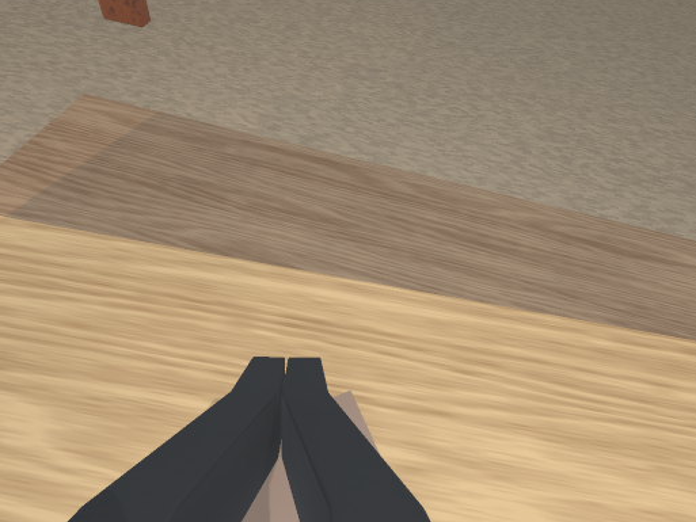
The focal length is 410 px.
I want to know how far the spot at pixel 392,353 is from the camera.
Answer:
approximately 0.177 metres
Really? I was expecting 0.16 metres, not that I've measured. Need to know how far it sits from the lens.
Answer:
approximately 0.177 metres
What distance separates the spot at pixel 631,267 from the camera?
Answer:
approximately 0.228 metres
